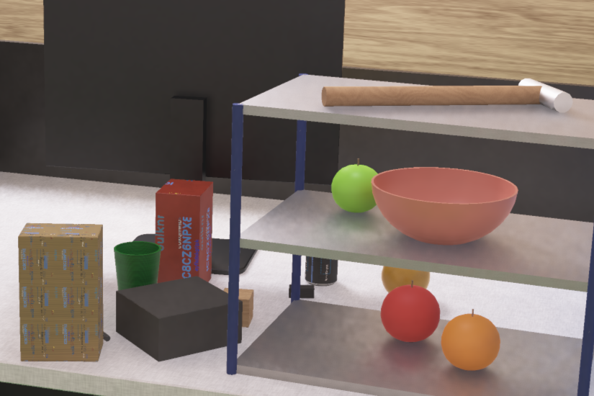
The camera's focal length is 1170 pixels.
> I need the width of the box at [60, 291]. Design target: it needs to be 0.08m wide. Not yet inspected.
Around 0.11m across.
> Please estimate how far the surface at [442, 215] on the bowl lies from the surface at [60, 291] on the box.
About 0.51m.
